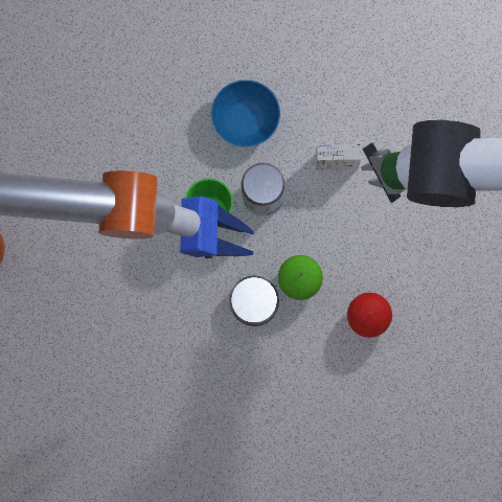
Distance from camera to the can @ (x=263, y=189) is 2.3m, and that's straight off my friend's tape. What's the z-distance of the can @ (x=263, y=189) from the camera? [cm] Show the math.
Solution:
Depth ≈ 230.0 cm (as stated)
No estimate is needed, so the answer is 230.0 cm.
